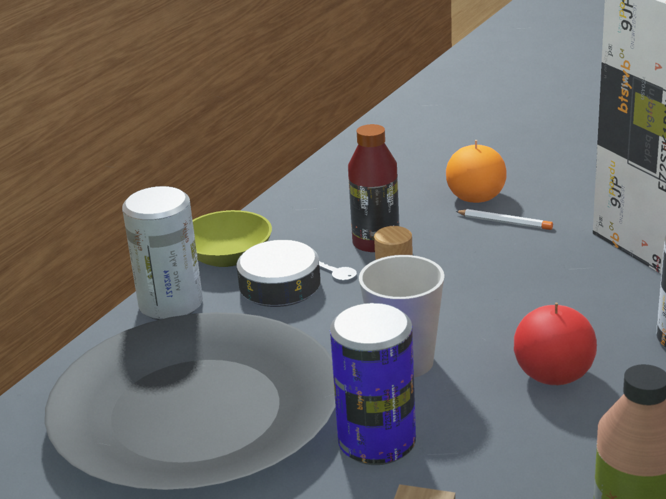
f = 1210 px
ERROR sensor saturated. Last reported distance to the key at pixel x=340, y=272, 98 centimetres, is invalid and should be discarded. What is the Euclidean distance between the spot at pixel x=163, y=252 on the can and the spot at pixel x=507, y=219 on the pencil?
I get 40 centimetres.

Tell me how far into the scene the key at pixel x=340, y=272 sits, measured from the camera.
Estimated at 127 centimetres.

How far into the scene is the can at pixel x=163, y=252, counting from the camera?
Roughly 117.3 centimetres.

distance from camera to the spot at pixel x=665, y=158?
The camera is 117.8 centimetres from the spot at pixel x=665, y=158.

